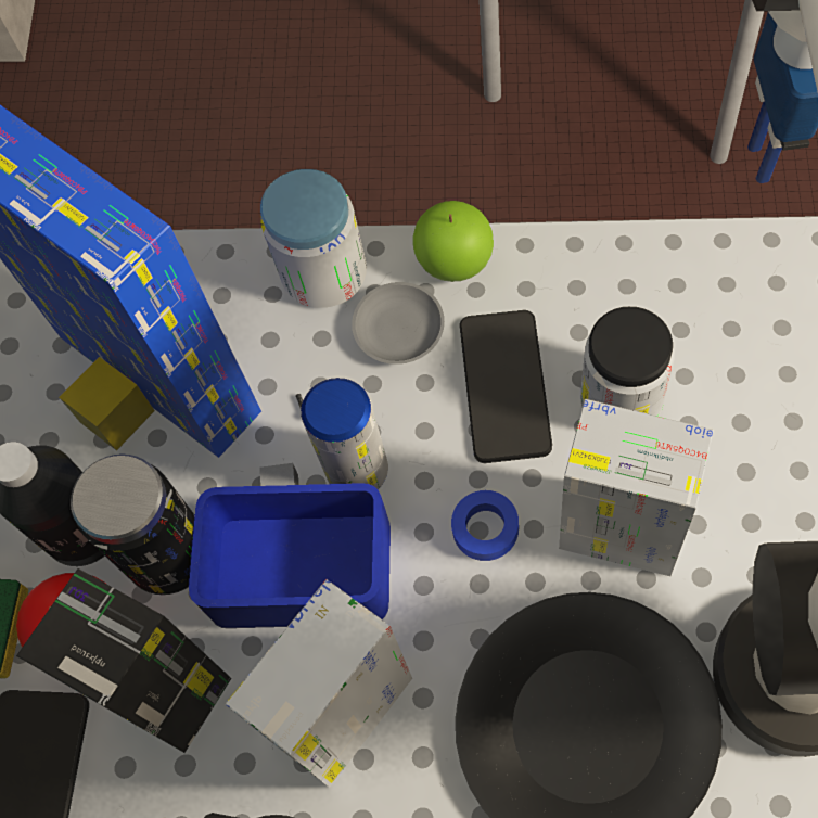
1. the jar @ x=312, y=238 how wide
Approximately 75 millimeters.
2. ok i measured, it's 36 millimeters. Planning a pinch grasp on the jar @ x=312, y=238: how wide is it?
36 millimeters.
